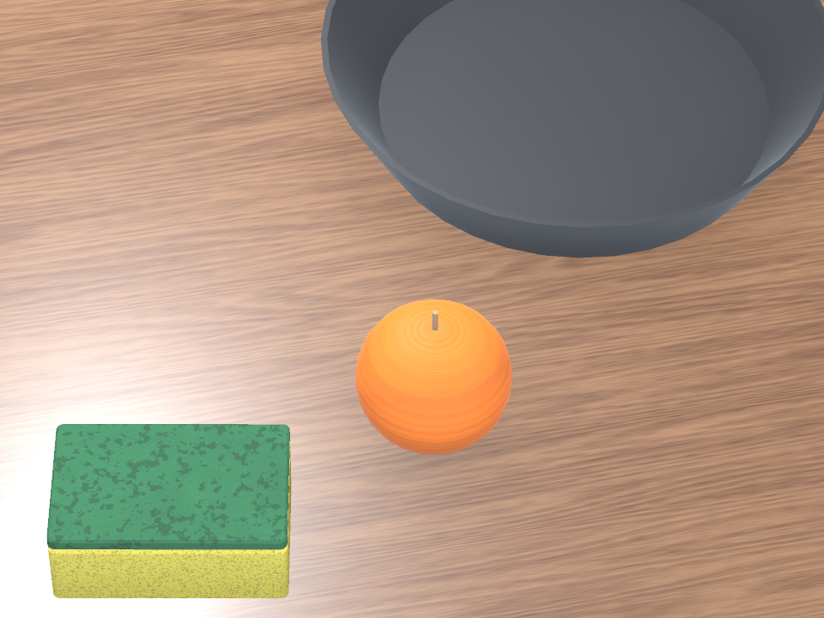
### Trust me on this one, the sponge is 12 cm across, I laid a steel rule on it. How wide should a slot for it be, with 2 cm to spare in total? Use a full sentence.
Going by the figure you gave, it's 14 cm.

